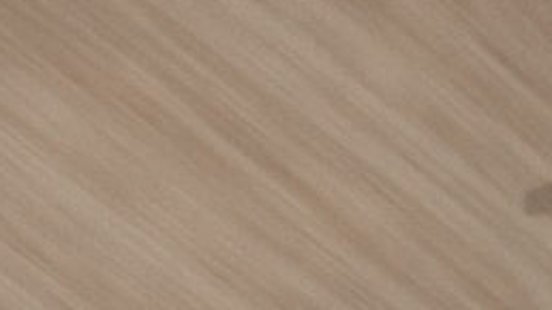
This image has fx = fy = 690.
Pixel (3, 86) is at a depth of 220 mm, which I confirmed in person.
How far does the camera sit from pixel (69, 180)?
227 mm

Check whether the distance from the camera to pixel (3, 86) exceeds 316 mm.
No

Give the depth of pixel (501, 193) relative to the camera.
226 mm

